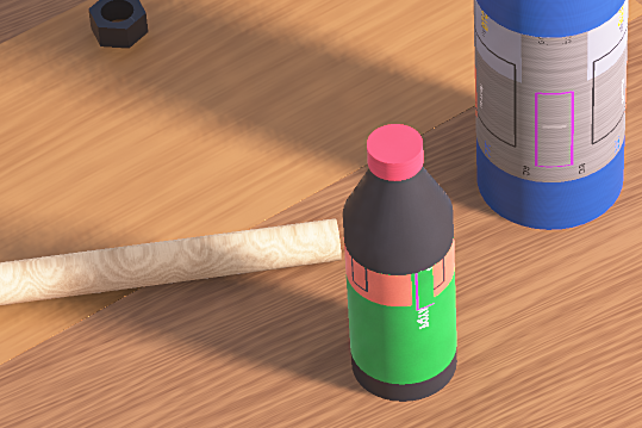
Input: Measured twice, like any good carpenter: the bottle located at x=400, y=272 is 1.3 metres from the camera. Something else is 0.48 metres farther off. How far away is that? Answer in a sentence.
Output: That comes to 1.78 metres.
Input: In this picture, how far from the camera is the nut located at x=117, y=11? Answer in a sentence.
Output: The depth at the nut located at x=117, y=11 is 1.52 metres.
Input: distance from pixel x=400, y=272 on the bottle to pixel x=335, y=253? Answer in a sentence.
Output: The vector from pixel x=400, y=272 on the bottle to pixel x=335, y=253 has a length of 0.1 metres.
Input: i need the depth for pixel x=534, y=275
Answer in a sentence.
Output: Measured from the camera, pixel x=534, y=275 is 1.4 metres away.
